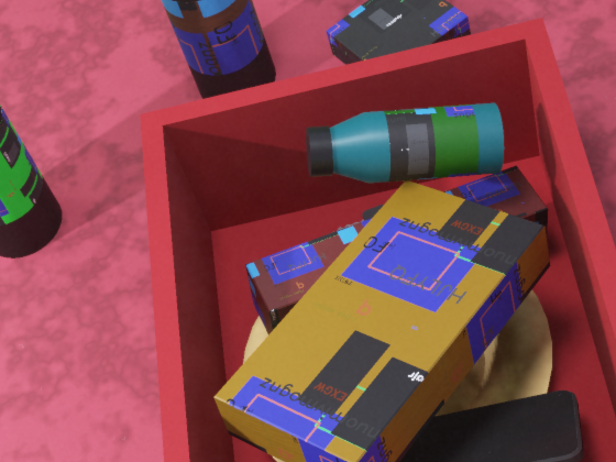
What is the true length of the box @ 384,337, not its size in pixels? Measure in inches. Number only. 7.5
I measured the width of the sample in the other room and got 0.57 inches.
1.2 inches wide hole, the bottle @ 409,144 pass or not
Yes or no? no
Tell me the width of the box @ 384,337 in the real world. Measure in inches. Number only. 4
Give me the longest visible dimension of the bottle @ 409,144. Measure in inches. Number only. 4.5
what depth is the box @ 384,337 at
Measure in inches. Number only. 30.1
